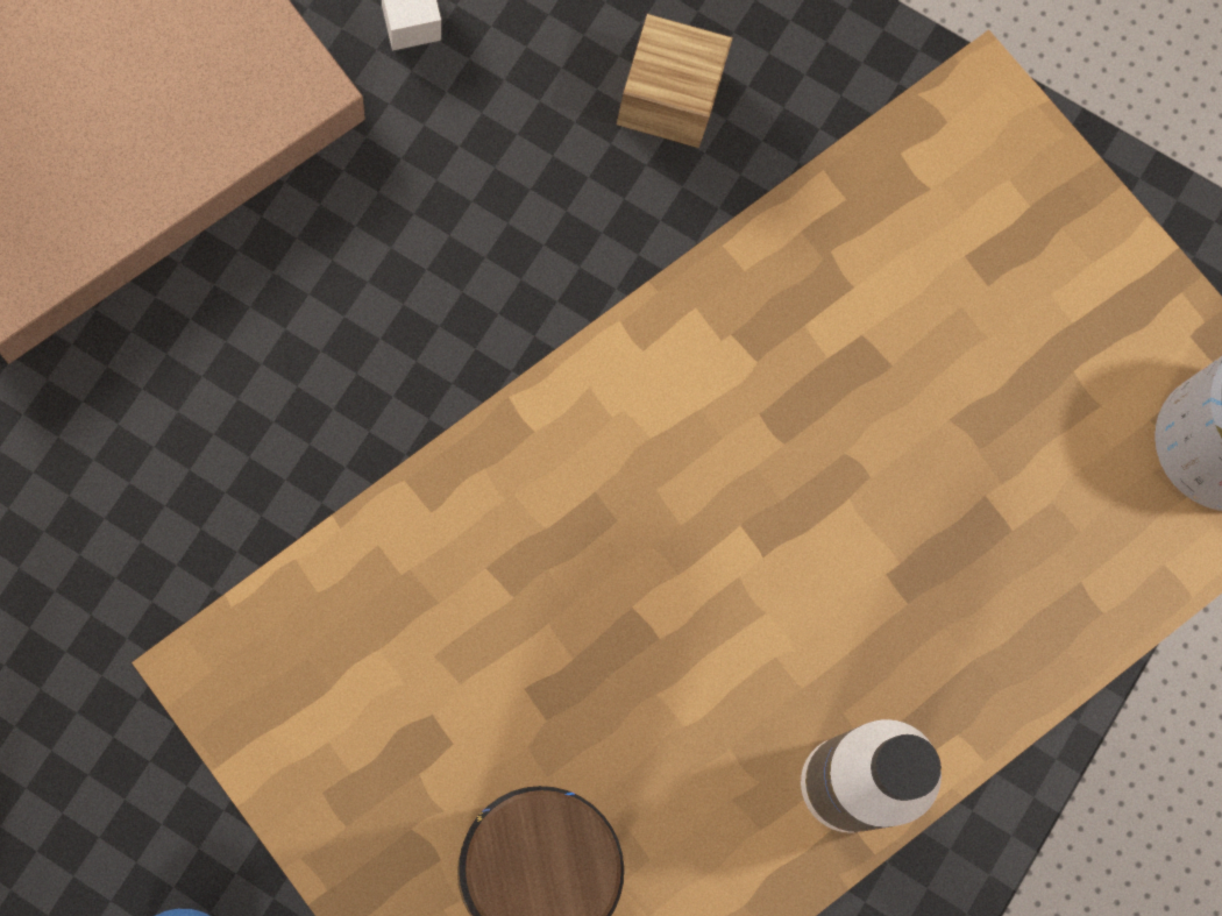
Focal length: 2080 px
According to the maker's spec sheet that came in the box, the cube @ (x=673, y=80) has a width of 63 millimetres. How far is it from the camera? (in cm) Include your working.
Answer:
Physical span ~ 6.3 cm (your figure)
Edge pixels: (631, 68), (715, 93)
Apparent span = sqrt((715 - 631)**2 + (93 - 68)**2) = 88 px
Distance = focal length * physical span / apparent span = 2080 * 6.3 / 88 = 148.9 cm
